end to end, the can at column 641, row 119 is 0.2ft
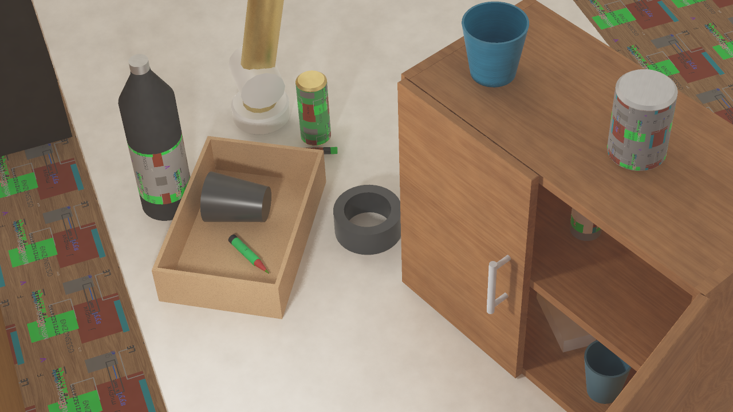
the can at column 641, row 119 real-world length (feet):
0.2
